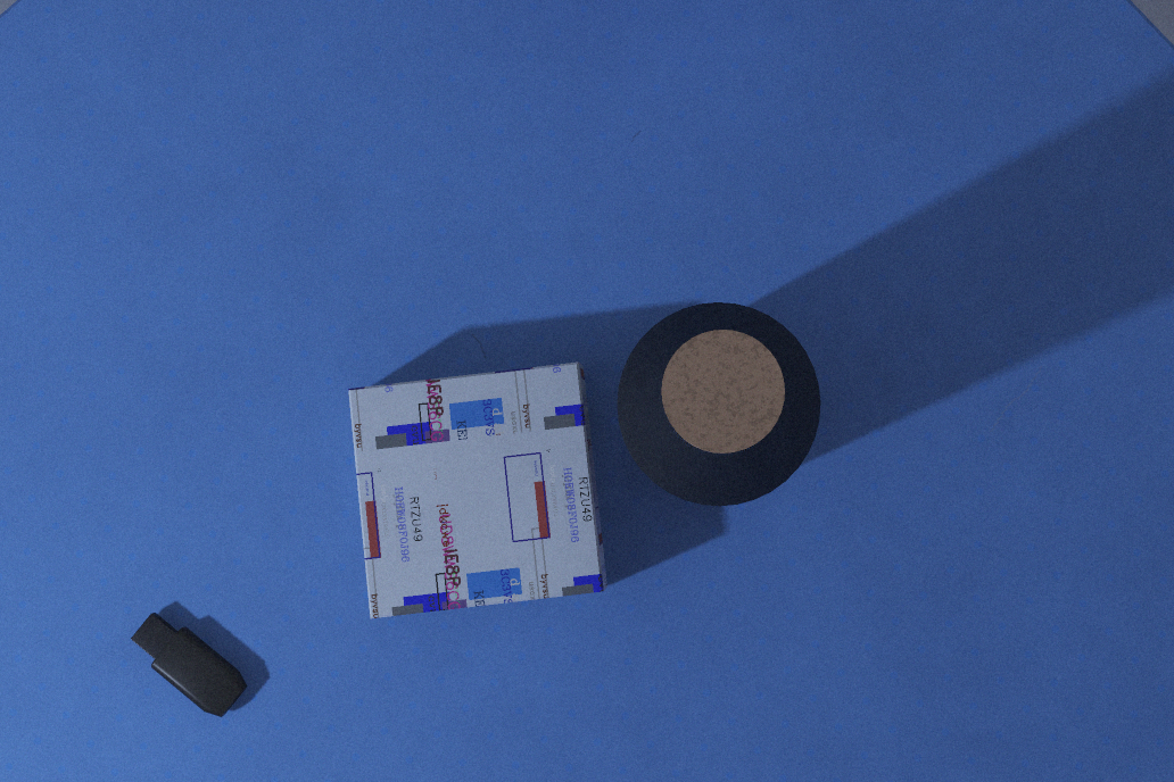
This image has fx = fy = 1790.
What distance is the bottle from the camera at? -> 0.44 m
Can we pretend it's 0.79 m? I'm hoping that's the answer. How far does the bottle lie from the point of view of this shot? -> 0.44 m
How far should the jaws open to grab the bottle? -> 0.06 m
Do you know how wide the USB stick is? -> 0.02 m
